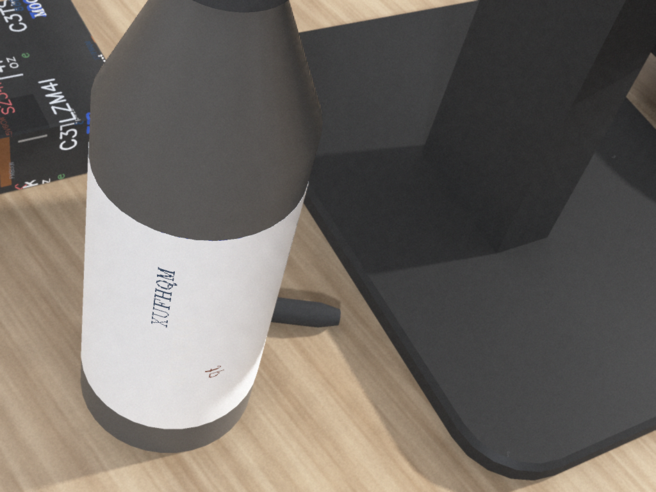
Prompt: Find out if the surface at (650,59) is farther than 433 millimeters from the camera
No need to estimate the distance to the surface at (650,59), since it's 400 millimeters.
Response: no

